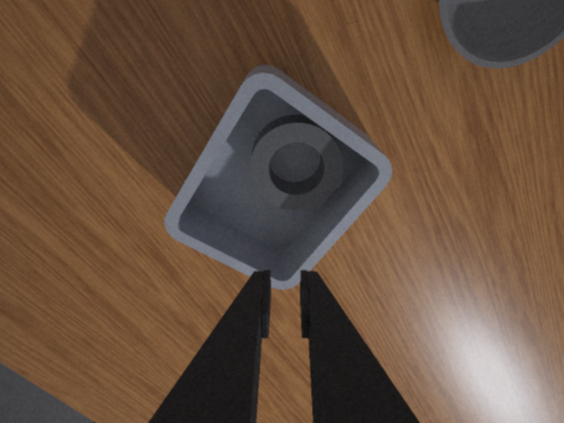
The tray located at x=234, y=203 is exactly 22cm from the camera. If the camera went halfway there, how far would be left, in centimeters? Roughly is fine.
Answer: It works out to 11cm.
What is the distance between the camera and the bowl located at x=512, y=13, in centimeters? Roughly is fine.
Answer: Depth: 17cm.
